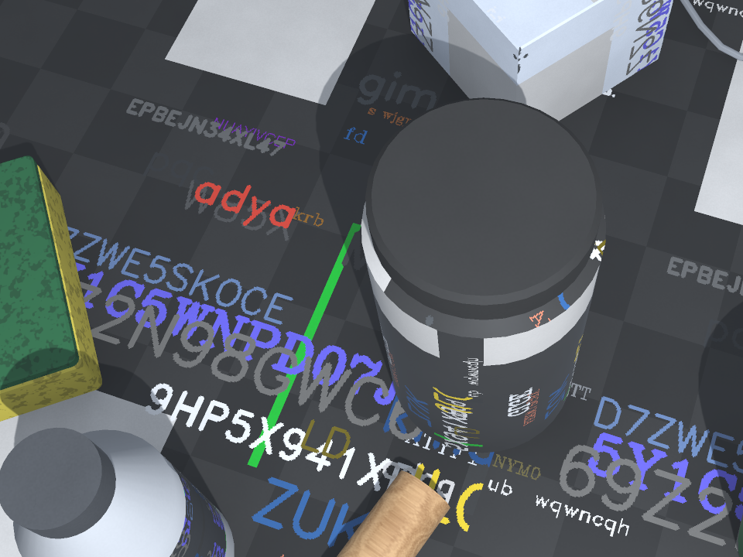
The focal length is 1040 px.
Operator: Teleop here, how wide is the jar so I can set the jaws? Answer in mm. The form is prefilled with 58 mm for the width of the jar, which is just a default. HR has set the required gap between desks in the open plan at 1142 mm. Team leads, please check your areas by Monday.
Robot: 74
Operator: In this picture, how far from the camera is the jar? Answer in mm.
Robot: 302
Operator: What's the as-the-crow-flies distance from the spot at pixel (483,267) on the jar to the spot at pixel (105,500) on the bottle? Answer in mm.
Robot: 131
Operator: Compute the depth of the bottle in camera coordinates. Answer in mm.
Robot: 308
